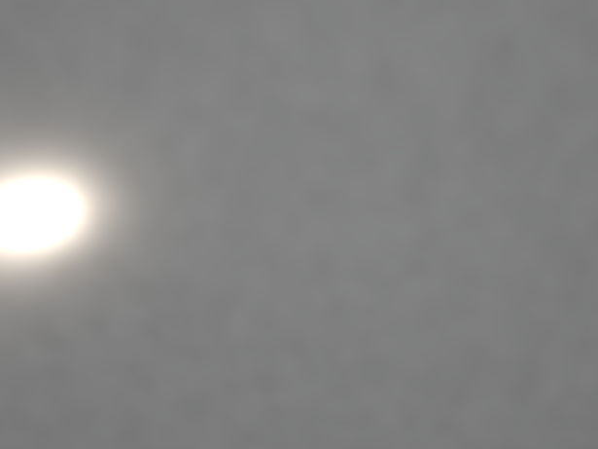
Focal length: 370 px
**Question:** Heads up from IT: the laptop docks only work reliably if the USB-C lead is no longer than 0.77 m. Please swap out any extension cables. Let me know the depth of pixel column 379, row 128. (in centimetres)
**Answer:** 0.7 cm

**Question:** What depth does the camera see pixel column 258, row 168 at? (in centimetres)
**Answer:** 0.7 cm

